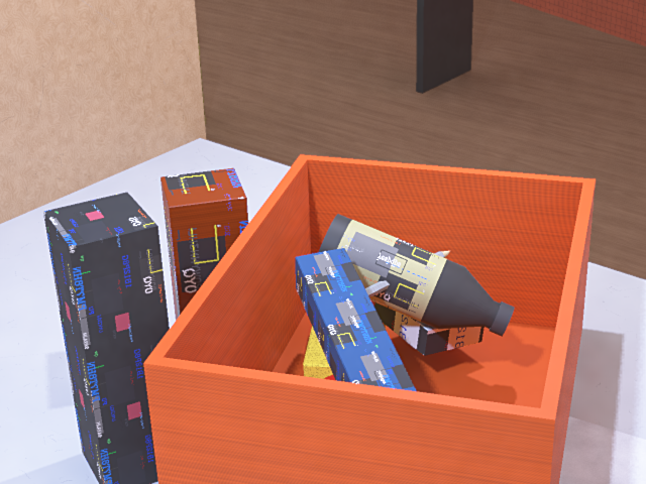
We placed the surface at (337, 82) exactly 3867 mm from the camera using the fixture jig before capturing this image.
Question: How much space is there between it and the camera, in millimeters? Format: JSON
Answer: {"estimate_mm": 3867}

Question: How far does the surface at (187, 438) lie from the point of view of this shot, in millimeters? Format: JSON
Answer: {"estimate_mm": 770}

